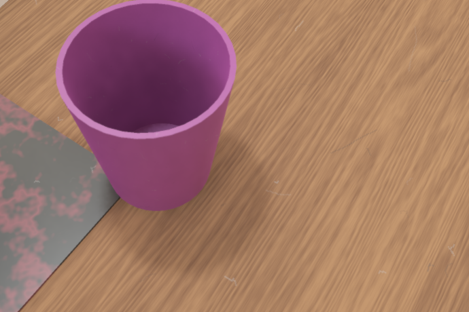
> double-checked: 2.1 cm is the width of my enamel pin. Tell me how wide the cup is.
For the cup, the width is 8.1 cm.
